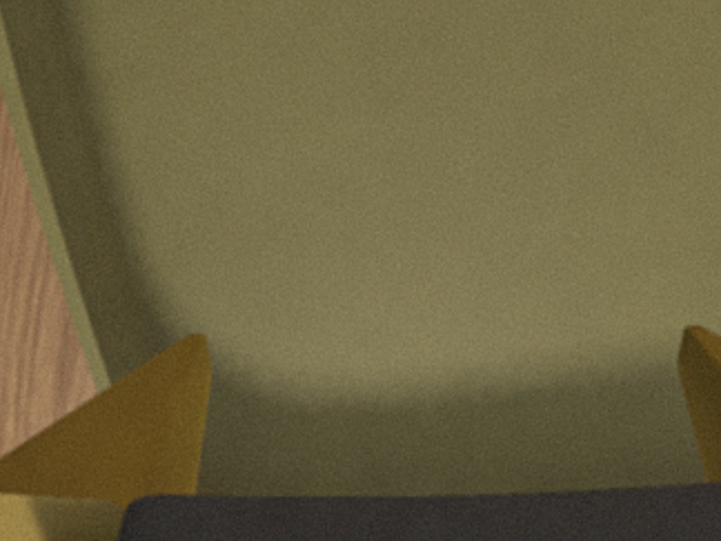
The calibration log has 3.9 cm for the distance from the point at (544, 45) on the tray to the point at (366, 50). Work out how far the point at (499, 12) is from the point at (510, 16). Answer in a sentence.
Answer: The straight-line distance between the point at (499, 12) and the point at (510, 16) is 0.3 cm.
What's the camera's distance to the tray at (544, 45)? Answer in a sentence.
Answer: The distance from the camera to the tray at (544, 45) is 20.4 cm.
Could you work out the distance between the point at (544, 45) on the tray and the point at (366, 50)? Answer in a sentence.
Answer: Measured in 3D, the distance from the point at (544, 45) on the tray to the point at (366, 50) is 3.9 cm.
